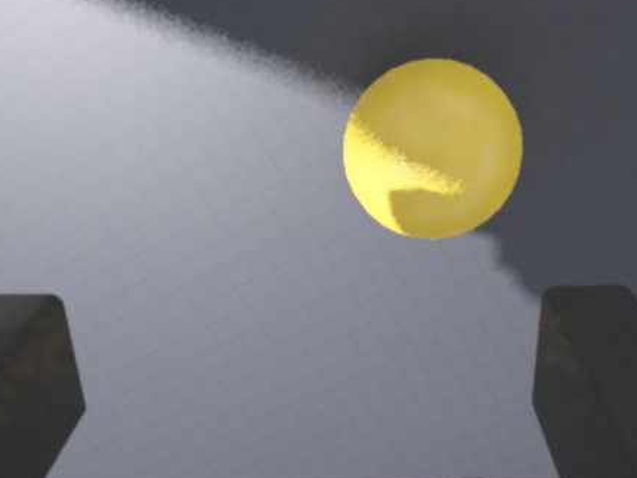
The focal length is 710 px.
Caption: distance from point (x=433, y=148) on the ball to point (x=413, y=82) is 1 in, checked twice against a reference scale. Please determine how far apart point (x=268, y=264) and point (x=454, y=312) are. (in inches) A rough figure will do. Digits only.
3

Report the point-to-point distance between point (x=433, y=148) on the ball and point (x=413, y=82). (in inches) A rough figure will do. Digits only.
1

